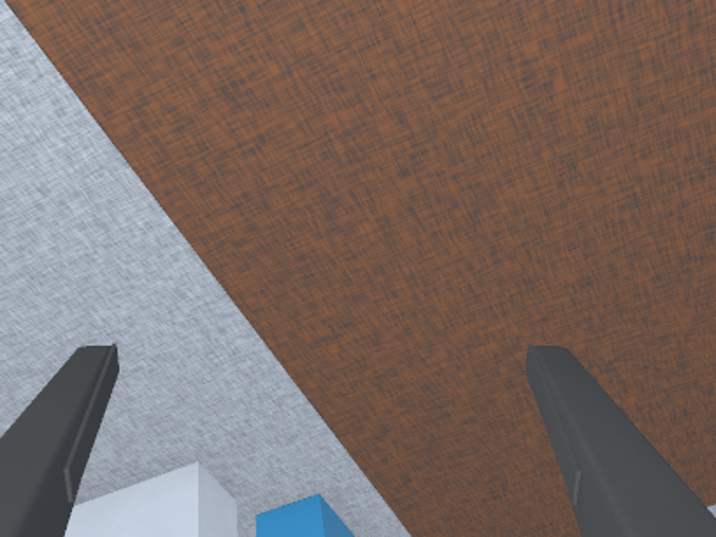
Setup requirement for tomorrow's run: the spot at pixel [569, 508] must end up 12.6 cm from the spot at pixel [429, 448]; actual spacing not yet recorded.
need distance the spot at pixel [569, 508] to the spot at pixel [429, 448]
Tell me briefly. Estimated: 15.4 cm.
